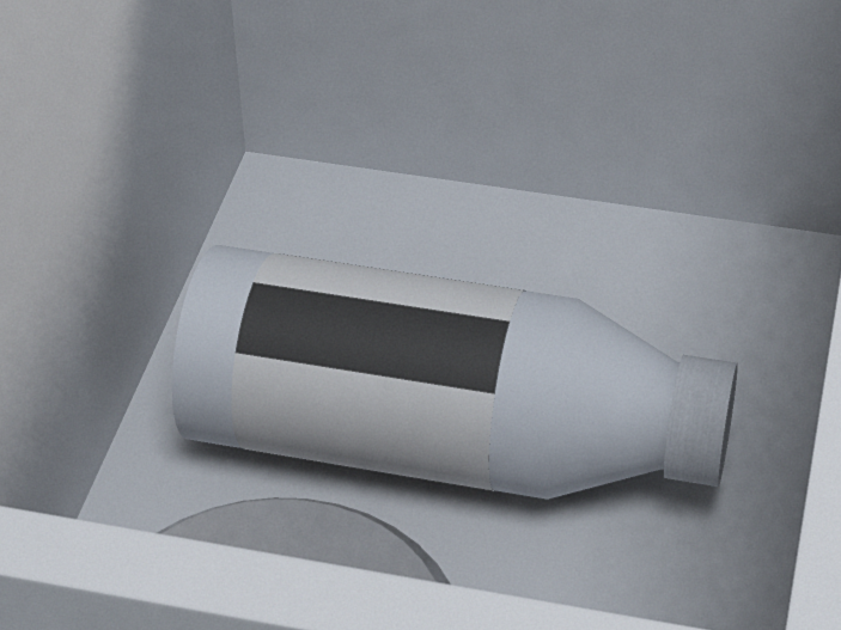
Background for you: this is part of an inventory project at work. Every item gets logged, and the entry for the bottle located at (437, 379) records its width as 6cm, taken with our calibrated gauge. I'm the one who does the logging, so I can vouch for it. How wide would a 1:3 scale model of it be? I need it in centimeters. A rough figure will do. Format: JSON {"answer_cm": 2}
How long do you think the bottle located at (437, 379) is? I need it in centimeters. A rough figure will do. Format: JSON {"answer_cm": 17}
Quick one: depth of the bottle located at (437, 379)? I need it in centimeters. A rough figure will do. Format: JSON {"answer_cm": 66}
